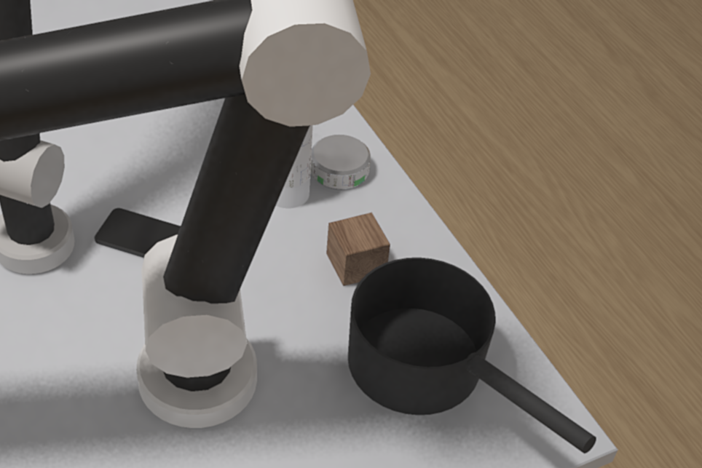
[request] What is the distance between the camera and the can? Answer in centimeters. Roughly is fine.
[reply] Approximately 152 cm.
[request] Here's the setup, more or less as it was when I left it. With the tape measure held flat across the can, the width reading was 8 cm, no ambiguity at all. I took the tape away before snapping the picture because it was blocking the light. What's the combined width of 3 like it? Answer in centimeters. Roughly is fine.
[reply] 24 cm.
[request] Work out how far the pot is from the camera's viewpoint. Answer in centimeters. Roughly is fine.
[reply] Approximately 134 cm.
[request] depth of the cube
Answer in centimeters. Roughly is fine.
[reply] Approximately 135 cm.
